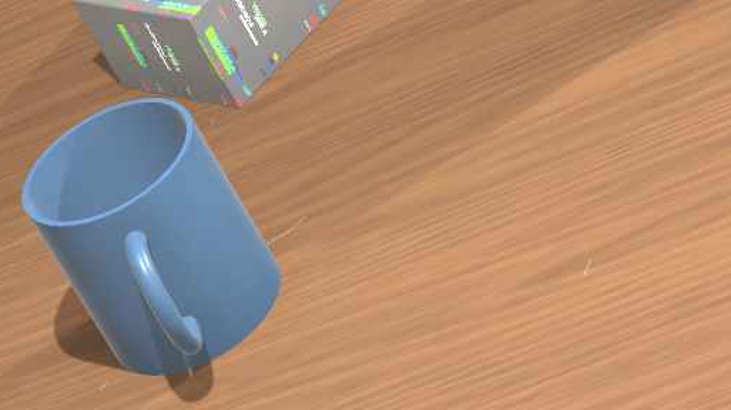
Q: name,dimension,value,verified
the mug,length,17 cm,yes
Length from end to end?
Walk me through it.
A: True size ≈ 17.0 cm (from the question)
There's nothing to calculate: the length is 17.0 cm.
